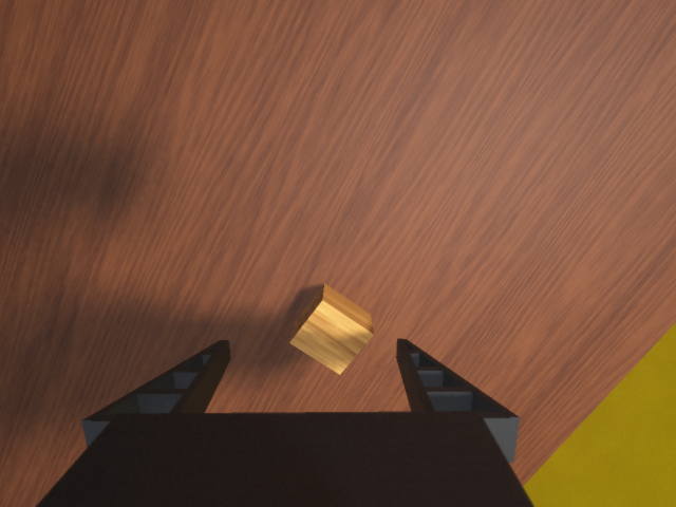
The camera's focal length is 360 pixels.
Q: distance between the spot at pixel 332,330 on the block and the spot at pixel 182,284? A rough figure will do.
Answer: 0.08m.
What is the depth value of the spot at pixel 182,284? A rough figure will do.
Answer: 0.18m.
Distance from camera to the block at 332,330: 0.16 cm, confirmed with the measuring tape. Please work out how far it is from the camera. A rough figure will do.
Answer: It looks closer to 0.16m, so I'd double-check that 0.16 cm.
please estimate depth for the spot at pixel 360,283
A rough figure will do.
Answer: 0.18m.
